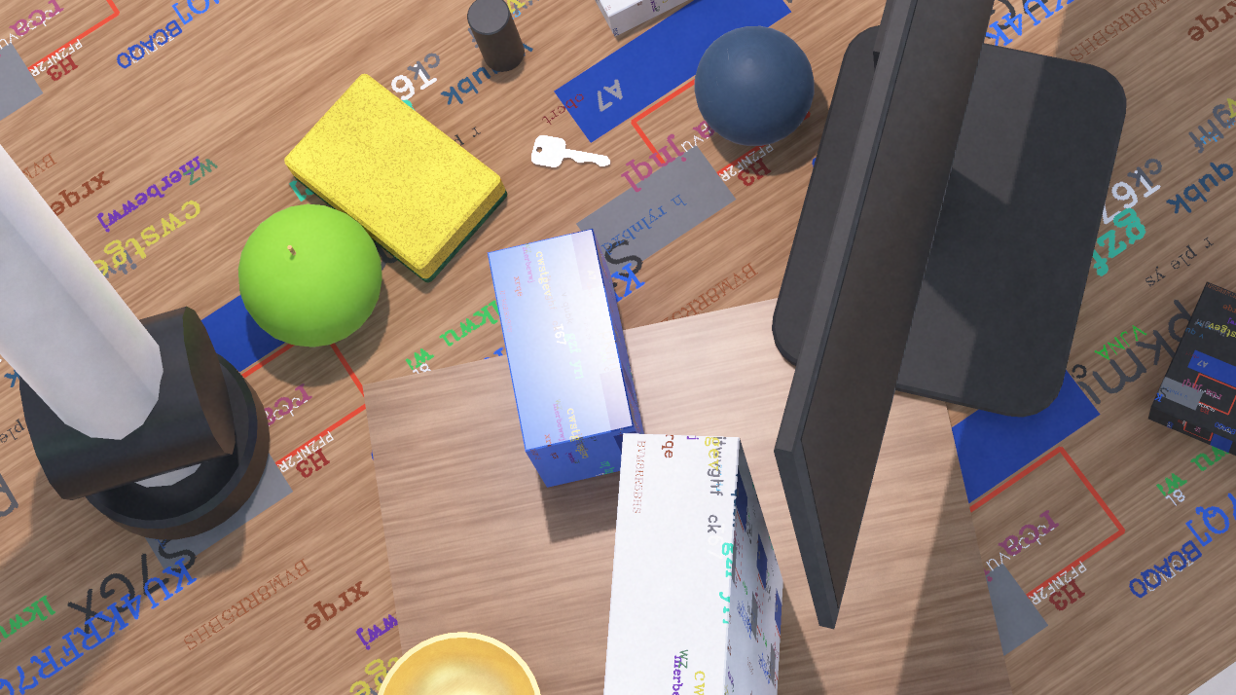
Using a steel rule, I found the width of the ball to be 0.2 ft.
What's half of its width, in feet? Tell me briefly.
That comes to 0.1 ft.
